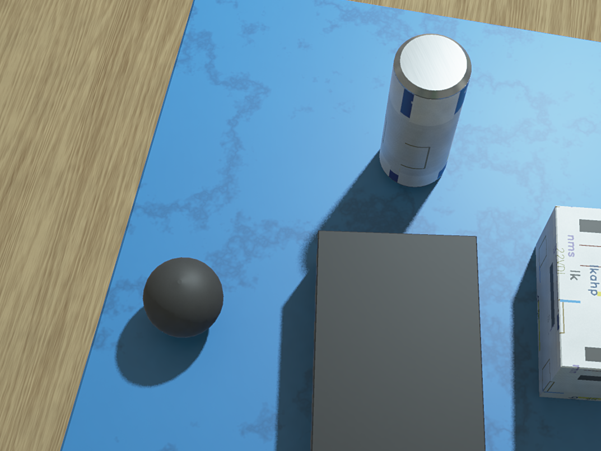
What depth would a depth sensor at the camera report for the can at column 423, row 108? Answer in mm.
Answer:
718 mm
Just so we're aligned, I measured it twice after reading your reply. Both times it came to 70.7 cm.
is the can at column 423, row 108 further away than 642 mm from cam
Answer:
Yes
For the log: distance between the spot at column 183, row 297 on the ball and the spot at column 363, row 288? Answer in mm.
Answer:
122 mm
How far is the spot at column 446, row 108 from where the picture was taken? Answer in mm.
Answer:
710 mm
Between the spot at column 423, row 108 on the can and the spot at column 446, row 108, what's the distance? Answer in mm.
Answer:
16 mm
